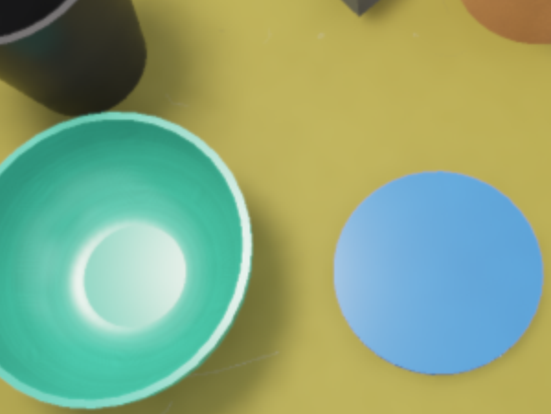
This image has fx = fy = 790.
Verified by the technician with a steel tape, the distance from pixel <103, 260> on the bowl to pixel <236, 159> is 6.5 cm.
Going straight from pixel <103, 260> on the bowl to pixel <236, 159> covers 6.5 cm.
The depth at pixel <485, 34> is 31.9 cm.
